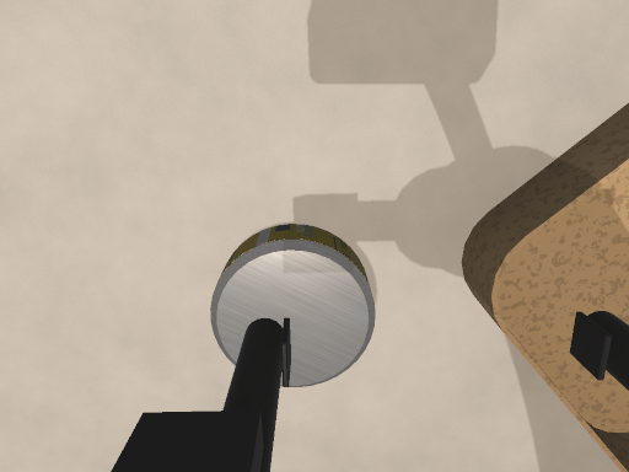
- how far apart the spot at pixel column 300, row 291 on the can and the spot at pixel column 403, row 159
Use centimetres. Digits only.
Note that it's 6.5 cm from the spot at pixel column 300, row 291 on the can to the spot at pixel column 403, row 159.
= 6.5
